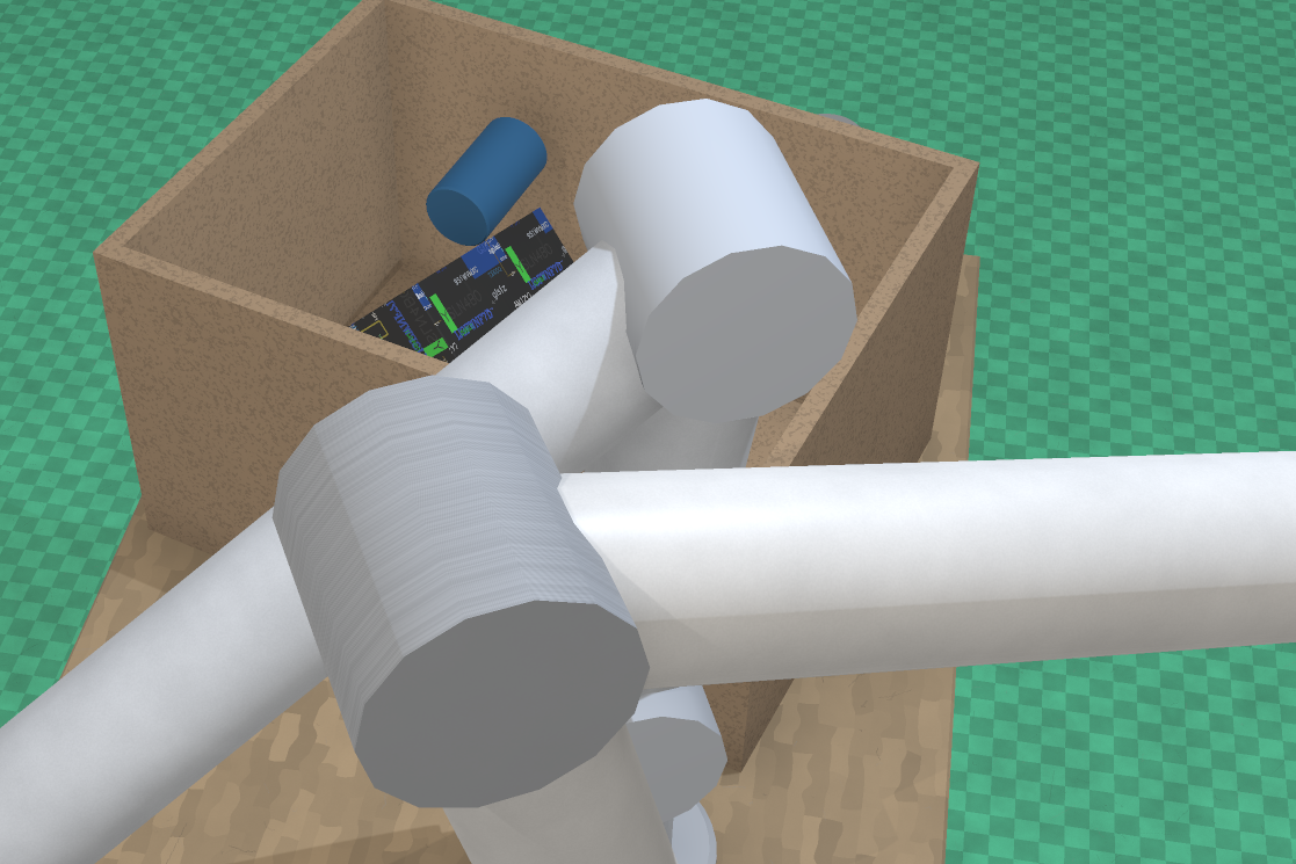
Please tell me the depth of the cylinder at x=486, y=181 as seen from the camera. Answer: 1.25 meters
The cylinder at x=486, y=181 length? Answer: 0.09 meters
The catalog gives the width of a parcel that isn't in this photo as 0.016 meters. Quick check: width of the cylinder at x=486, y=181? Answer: 0.04 meters
